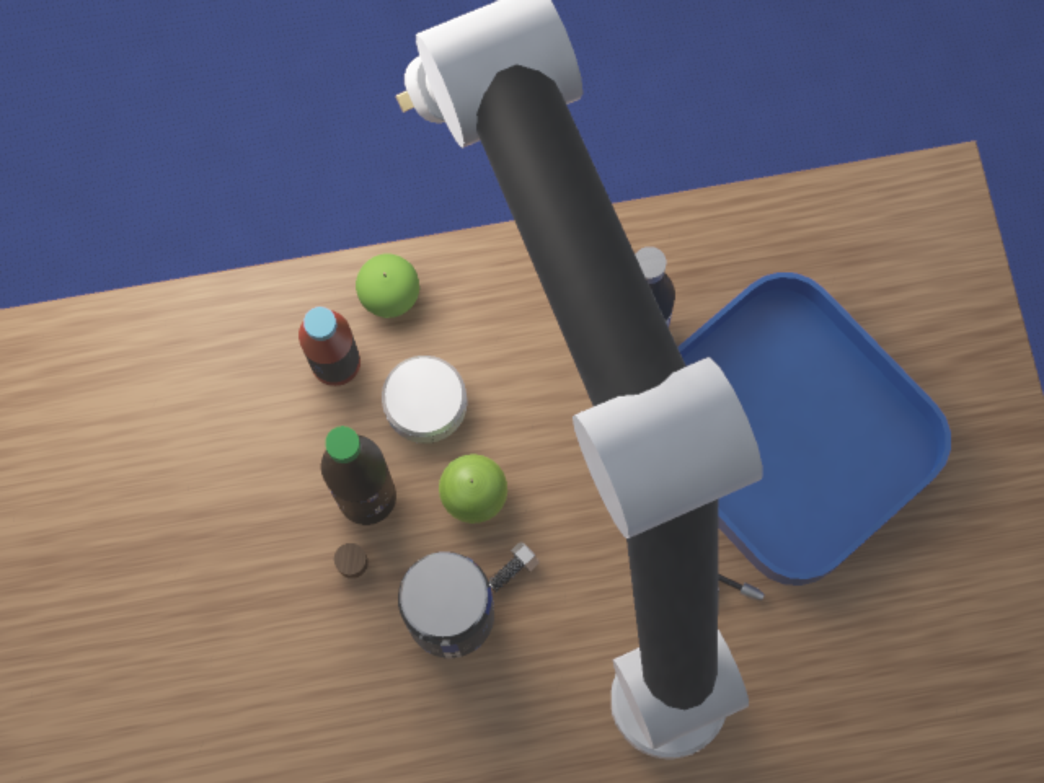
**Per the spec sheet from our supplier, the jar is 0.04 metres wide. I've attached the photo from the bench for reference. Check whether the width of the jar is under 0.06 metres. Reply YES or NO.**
YES

